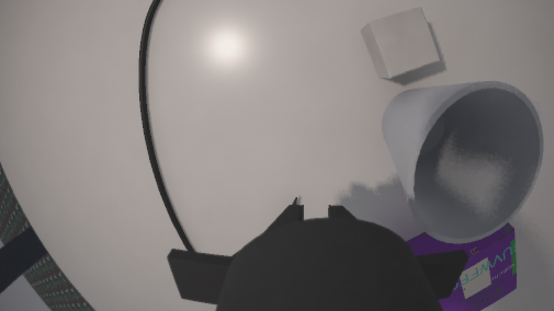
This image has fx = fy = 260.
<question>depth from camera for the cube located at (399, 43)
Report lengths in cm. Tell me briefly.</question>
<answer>Around 13.3 cm.</answer>
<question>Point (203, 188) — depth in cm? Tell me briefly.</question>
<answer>I'd estimate 22.9 cm.</answer>
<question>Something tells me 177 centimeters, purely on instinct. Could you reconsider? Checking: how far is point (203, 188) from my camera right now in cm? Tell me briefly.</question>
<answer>Its depth is about 22.9 cm.</answer>
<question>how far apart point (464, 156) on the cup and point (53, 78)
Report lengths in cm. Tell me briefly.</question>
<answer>approx 41.4 cm</answer>
